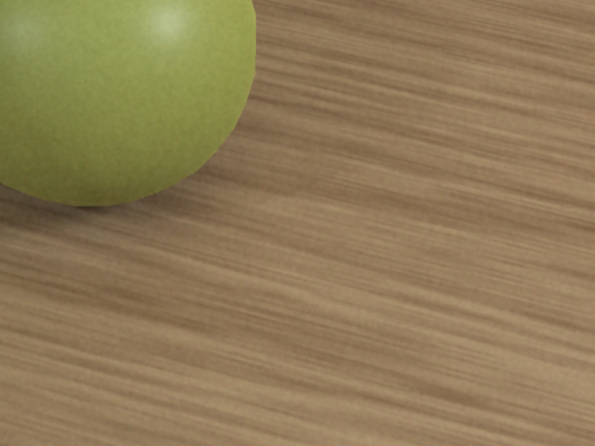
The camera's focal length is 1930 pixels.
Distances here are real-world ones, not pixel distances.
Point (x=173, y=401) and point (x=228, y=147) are 6.9 centimeters apart.
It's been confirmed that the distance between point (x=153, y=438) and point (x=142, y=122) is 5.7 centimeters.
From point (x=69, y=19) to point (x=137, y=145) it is 2.6 centimeters.
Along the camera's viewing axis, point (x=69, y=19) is 33.9 centimeters out.
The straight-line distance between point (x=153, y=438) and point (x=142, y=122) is 5.7 centimeters.
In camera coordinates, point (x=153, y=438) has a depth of 33.2 centimeters.
